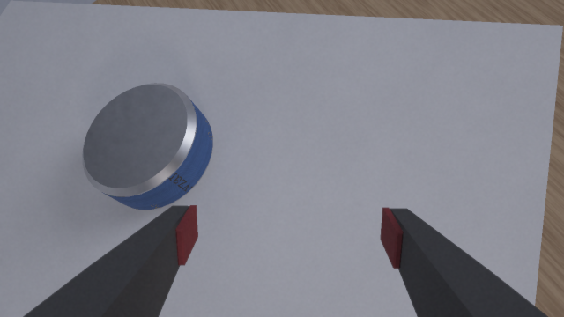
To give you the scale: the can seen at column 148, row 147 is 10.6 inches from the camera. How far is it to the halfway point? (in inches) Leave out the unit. 5.3
